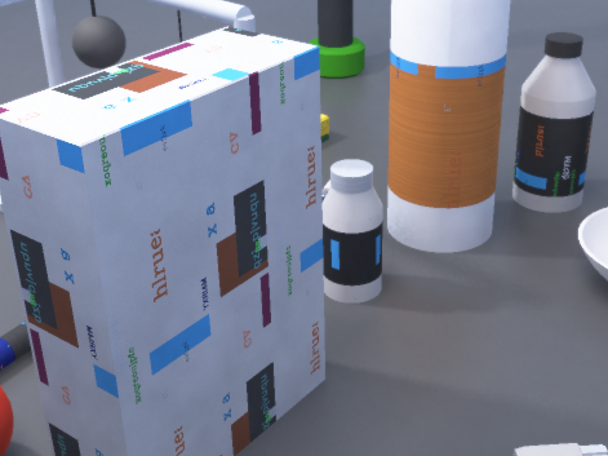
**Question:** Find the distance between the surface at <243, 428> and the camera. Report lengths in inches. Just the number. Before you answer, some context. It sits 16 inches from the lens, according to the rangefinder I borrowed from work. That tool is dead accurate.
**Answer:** 16

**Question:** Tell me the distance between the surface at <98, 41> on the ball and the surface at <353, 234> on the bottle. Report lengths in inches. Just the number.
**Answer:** 8

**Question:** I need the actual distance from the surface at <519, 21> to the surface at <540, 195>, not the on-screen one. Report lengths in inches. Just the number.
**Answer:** 18

